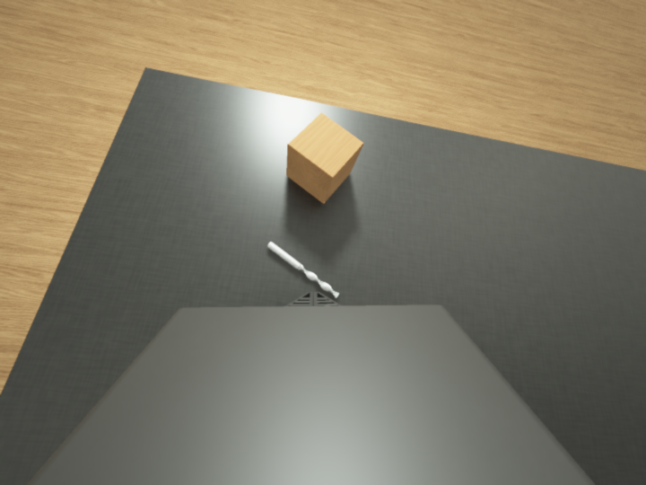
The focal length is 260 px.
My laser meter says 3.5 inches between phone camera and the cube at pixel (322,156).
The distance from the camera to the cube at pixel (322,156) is 3.5 inches.
